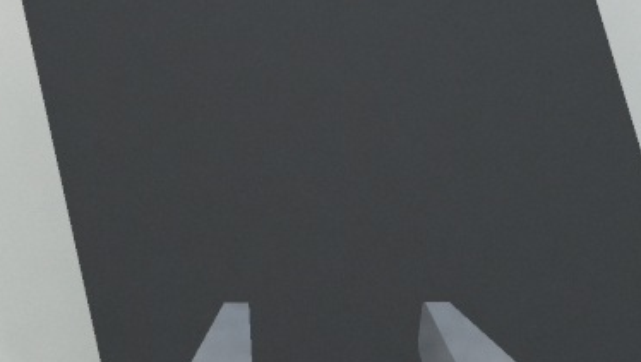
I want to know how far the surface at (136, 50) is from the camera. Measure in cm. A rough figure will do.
about 20 cm
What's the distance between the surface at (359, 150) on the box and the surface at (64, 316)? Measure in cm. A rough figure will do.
about 14 cm
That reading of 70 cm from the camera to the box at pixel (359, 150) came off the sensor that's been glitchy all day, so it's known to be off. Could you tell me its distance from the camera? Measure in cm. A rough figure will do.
about 19 cm
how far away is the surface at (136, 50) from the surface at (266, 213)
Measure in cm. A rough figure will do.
about 5 cm
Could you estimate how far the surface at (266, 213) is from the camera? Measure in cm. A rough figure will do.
about 19 cm
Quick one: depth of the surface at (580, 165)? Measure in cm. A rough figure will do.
about 18 cm
